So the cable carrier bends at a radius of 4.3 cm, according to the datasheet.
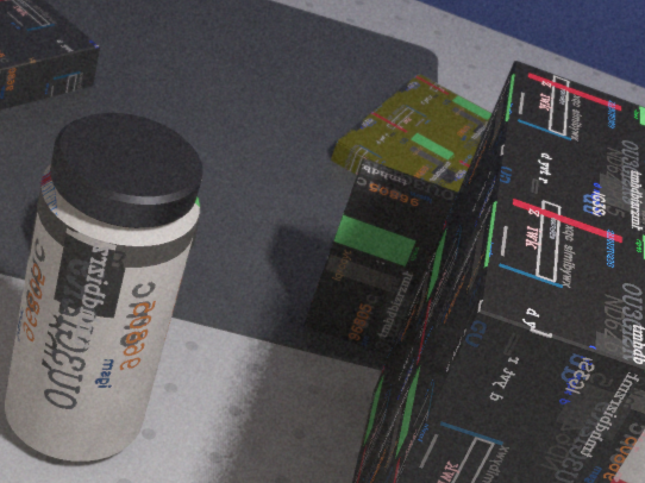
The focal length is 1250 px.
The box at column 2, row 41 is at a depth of 72.9 cm.
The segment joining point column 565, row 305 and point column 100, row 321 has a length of 19.2 cm.
